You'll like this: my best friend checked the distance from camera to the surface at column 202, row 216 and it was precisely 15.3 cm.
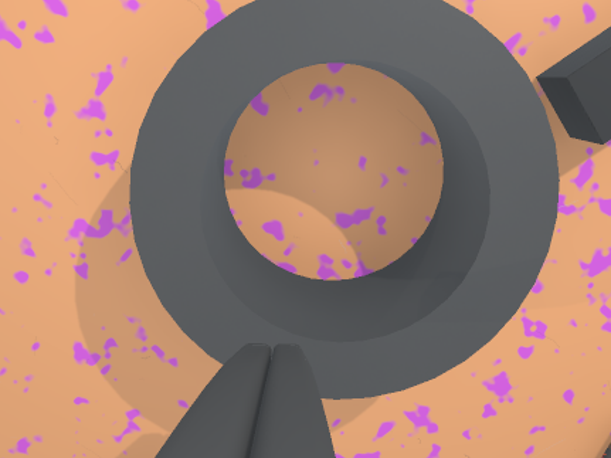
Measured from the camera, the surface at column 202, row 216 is 15.3 cm away.
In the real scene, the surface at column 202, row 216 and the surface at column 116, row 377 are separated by 10.3 cm, point to point.
